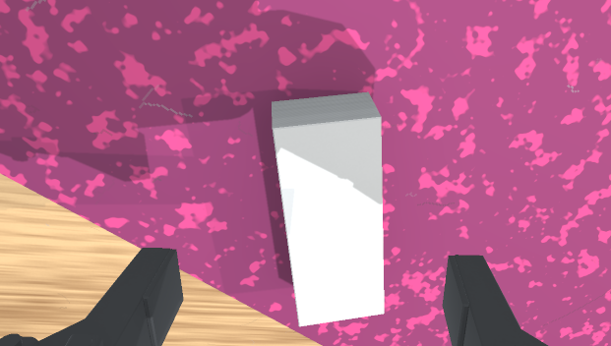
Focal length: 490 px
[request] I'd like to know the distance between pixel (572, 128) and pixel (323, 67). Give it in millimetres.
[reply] About 105 millimeters
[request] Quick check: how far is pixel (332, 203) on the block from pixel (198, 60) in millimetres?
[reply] About 66 millimeters
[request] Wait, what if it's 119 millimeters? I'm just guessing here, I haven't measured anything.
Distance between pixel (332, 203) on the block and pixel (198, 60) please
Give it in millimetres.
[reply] About 66 millimeters
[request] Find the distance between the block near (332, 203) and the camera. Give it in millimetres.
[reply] About 169 millimeters
